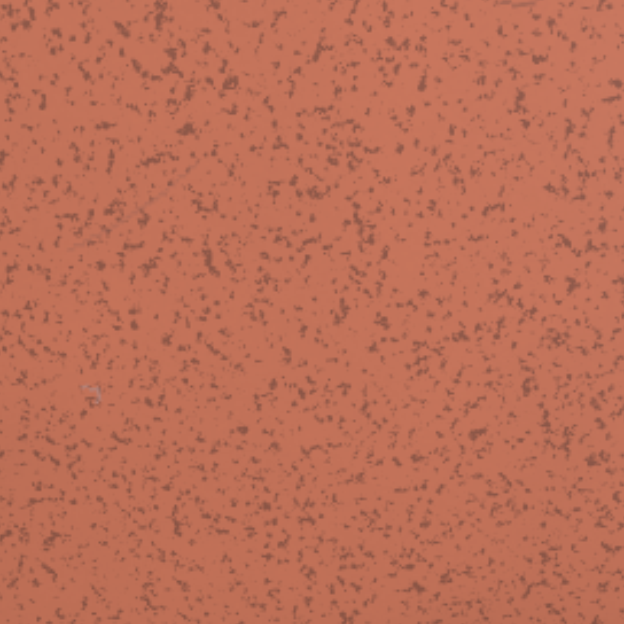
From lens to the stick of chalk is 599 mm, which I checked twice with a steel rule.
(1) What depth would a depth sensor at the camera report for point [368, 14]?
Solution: 121 mm from the camera.
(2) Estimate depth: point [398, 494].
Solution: Approximately 137 mm.
